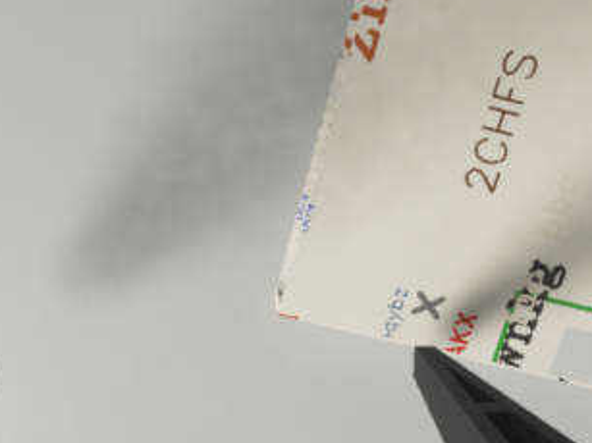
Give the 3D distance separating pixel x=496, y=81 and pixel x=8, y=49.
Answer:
94mm.
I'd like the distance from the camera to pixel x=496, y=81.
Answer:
127mm.
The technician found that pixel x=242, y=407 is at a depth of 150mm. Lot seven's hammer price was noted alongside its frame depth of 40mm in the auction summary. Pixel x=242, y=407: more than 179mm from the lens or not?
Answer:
No.
